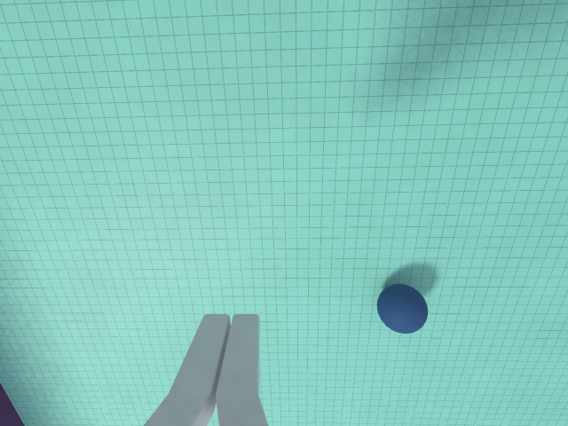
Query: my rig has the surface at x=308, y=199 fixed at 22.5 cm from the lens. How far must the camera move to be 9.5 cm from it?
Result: That would be 13 cm.
